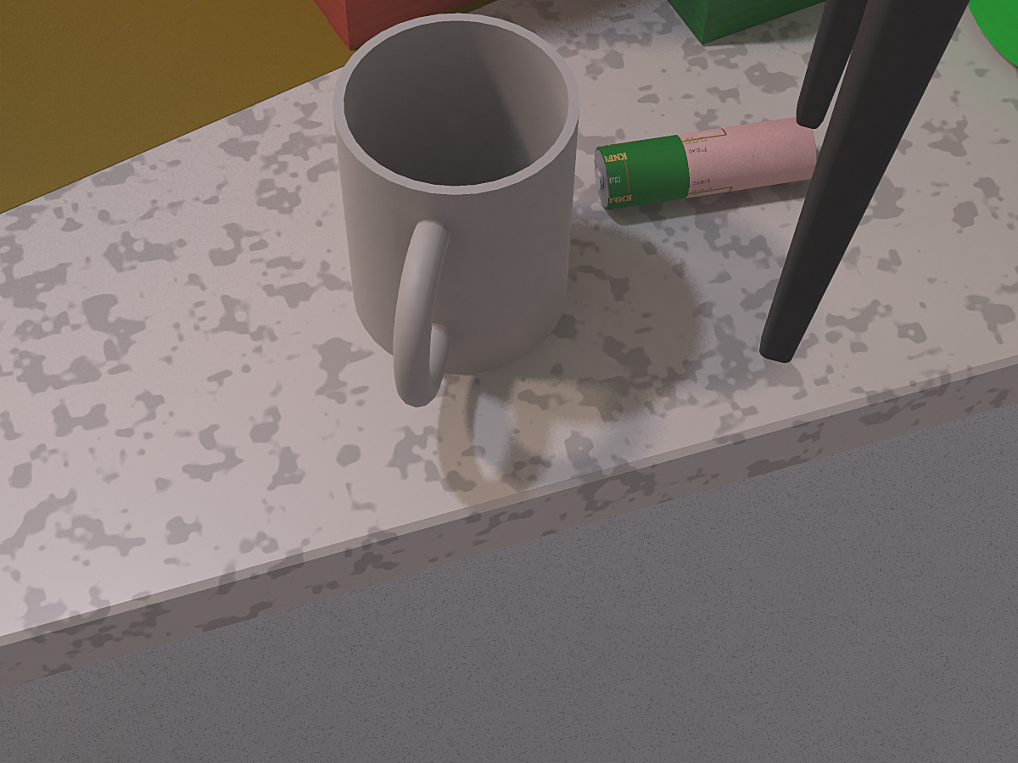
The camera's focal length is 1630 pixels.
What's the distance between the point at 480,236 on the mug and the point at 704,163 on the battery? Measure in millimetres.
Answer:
111
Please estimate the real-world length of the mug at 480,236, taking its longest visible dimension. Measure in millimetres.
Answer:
108
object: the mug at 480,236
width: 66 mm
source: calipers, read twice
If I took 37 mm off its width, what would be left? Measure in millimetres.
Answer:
29
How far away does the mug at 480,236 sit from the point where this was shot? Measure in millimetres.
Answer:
449
